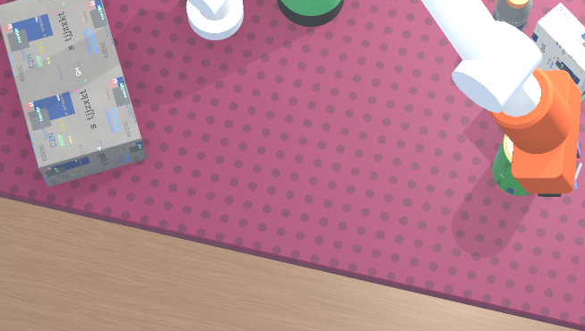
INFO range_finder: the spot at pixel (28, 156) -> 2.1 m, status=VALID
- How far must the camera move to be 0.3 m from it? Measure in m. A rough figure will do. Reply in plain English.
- That comes to 1.8 m.
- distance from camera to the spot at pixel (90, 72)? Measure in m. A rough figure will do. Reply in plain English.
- The camera is 2 m from the spot at pixel (90, 72).
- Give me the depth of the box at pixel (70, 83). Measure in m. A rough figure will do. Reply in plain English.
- The camera is 2 m from the box at pixel (70, 83).
